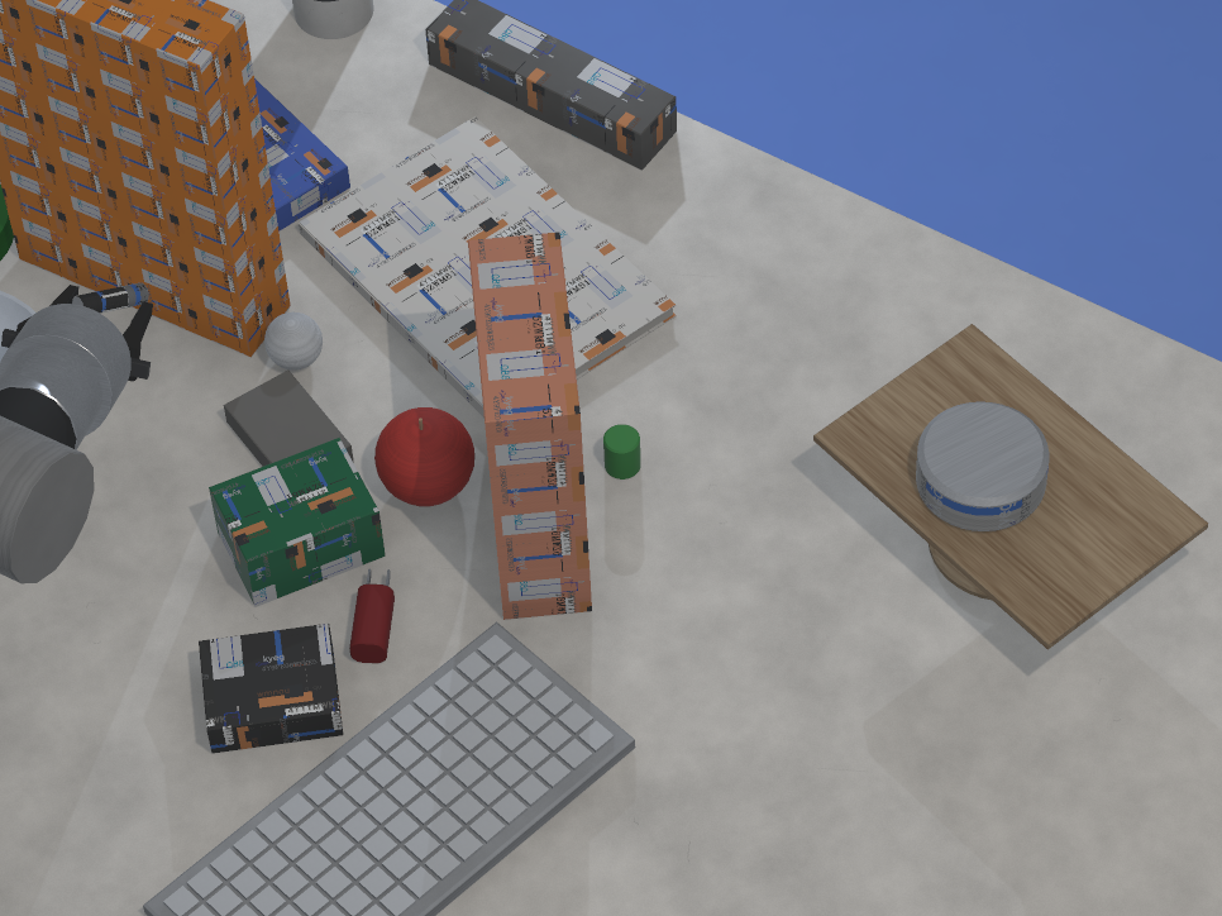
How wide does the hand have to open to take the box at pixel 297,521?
approx. 0.1 m
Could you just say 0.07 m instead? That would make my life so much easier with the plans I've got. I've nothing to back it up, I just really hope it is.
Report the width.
approx. 0.1 m
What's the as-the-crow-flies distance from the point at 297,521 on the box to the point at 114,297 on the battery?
approx. 0.19 m
